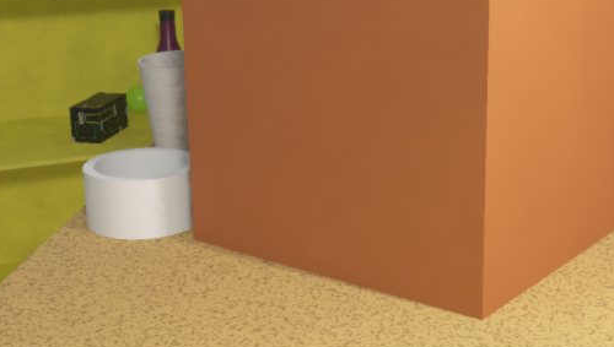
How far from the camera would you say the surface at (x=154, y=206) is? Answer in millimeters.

~906 millimetres

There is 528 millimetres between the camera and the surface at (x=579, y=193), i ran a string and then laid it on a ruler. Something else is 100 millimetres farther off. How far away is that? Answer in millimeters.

628 millimetres

